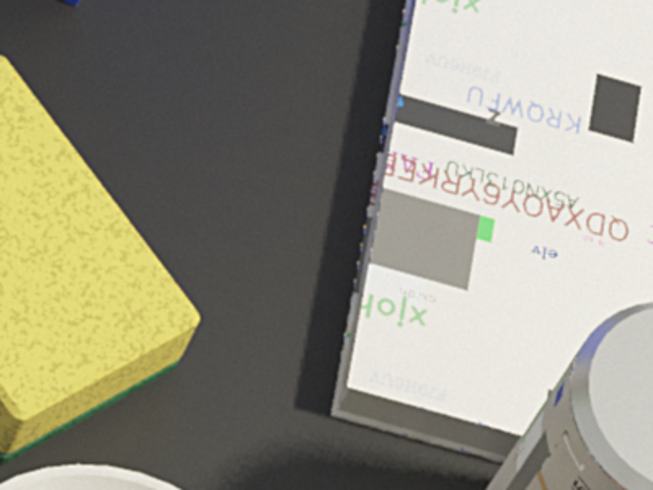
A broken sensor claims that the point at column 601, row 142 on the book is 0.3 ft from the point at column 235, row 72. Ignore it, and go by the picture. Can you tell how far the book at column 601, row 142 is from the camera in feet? 4.7
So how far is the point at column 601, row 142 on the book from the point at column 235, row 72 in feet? 0.4
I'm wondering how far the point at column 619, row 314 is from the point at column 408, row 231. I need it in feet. 0.4
